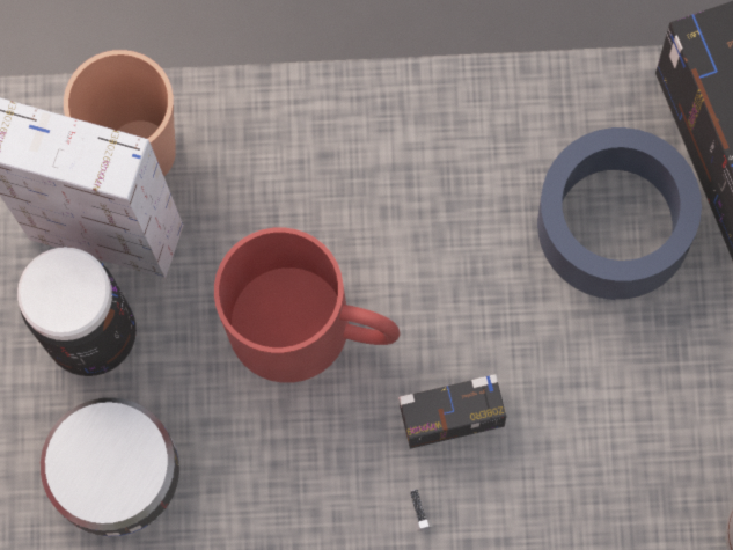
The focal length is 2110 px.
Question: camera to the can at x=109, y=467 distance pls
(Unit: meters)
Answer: Roughly 1.33 m.

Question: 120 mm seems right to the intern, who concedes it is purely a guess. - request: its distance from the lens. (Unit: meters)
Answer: It's about 1.33 m away.

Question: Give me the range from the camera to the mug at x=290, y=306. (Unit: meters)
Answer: 1.38 m from the camera.

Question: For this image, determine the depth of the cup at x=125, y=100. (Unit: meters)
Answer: Its depth is about 1.39 m.

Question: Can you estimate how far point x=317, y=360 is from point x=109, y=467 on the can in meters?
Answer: 0.15 m or so.

